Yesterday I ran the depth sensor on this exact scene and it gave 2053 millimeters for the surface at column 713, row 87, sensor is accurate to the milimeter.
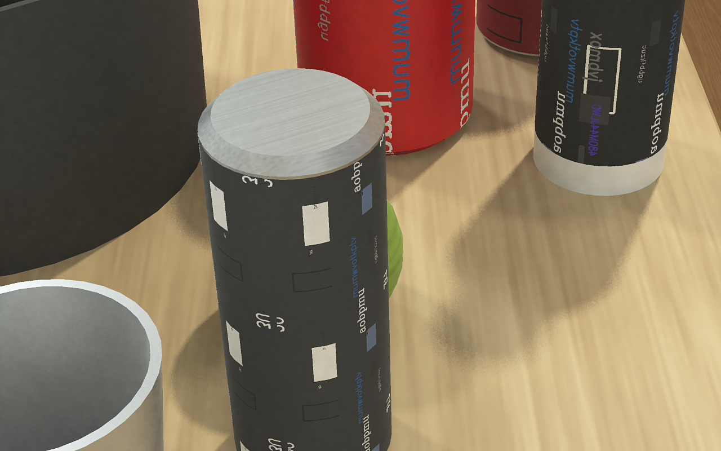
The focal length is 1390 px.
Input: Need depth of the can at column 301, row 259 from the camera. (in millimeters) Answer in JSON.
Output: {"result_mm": 337}
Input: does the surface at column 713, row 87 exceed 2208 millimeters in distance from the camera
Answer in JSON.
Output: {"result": false}
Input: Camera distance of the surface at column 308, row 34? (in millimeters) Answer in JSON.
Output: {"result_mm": 501}
